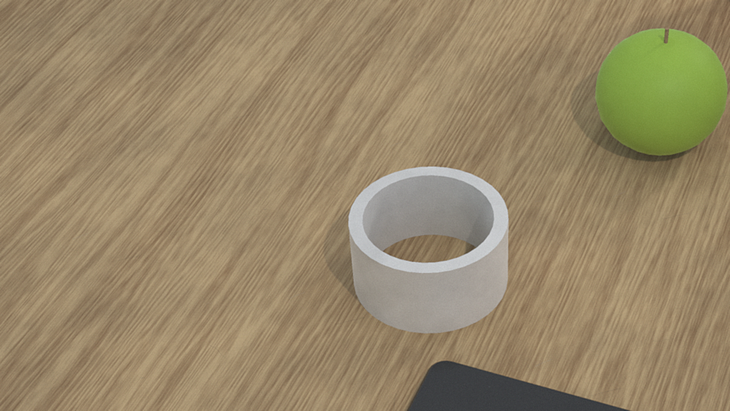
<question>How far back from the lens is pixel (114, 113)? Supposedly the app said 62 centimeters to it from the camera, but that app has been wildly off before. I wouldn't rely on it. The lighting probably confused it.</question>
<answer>~95.7 centimeters.</answer>
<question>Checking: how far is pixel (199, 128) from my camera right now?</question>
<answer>~93.8 centimeters.</answer>
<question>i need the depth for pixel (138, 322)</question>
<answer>~79.9 centimeters.</answer>
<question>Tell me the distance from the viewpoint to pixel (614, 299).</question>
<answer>~79 centimeters.</answer>
